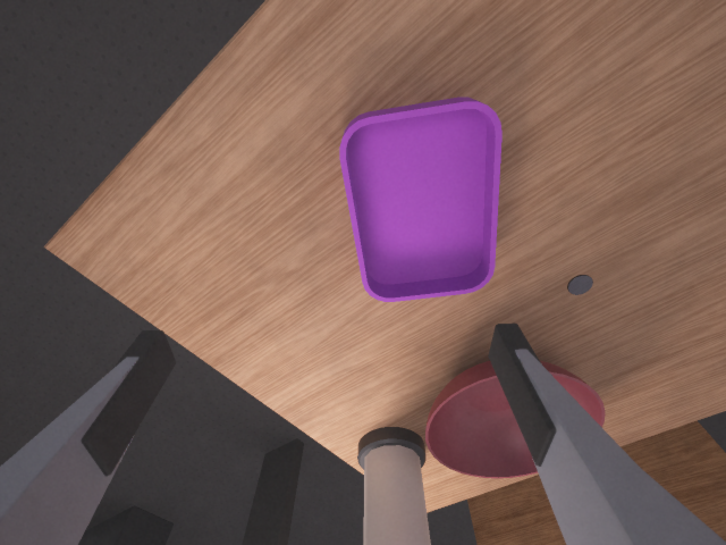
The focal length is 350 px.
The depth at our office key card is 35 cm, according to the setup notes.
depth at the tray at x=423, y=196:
29 cm
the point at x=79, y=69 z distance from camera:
84 cm
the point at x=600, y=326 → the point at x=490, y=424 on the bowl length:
17 cm
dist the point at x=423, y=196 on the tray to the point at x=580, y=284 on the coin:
18 cm
